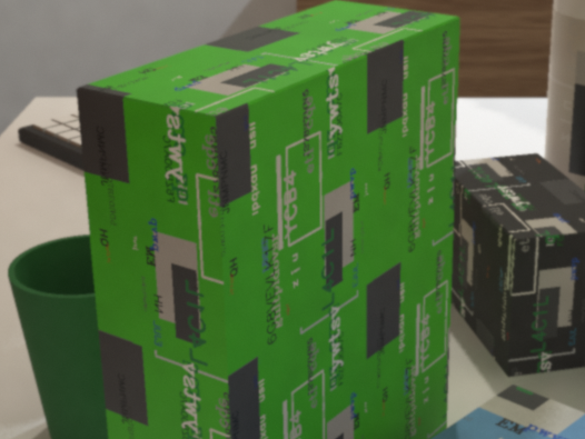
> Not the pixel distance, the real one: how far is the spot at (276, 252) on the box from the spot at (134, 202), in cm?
Straight-line distance, the spot at (276, 252) on the box to the spot at (134, 202): 5.4 centimeters.
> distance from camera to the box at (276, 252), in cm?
The distance from the camera to the box at (276, 252) is 44.7 centimeters.
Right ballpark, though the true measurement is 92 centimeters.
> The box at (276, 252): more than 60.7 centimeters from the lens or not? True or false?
true
